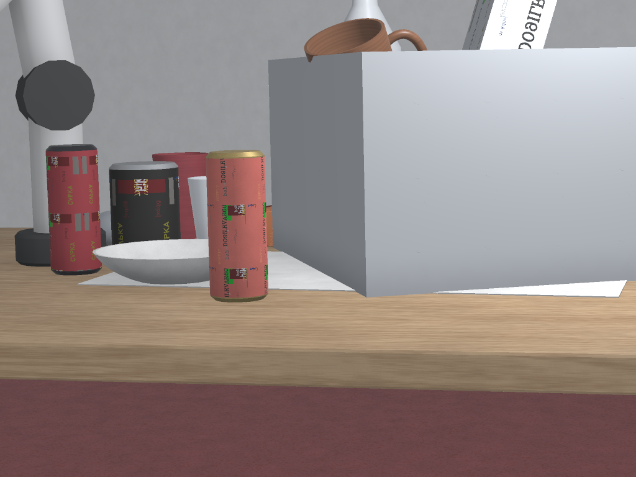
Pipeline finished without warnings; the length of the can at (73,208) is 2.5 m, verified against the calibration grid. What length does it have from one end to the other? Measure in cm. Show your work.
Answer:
2.5 m can't be right, so I'll go by the picture.
Distance ~ 141.7 cm
Edges: (71, 144), (76, 274)
Size in pixels = sqrt((76 - 71)**2 + (274 - 144)**2) = 130 px
Focal length ~ 1380 px
Real size = distance * size in pixels / focal length = 141.7 * 130 / 1380 = 13.3 cm
